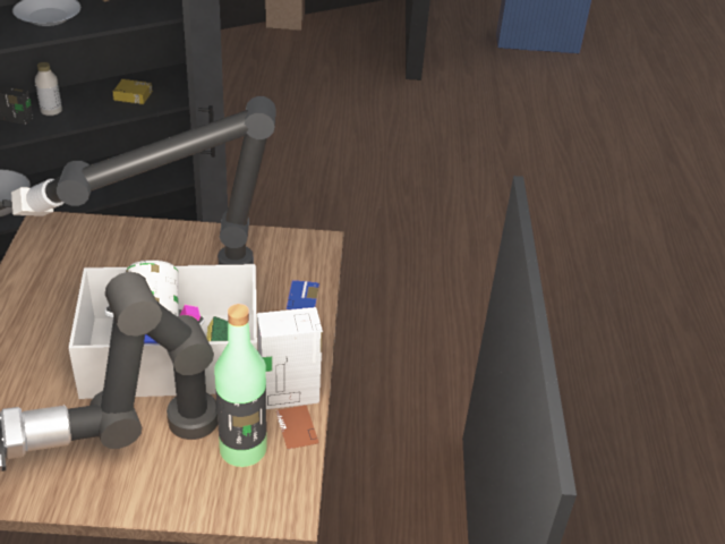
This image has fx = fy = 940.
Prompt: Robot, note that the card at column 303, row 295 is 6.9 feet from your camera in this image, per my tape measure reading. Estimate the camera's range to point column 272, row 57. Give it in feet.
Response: 14.9 feet.

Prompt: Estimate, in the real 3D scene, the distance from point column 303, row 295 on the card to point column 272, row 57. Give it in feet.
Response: 8.9 feet.

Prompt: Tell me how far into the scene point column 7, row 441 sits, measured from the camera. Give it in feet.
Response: 5.1 feet.

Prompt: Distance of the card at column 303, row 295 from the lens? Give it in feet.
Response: 6.9 feet.

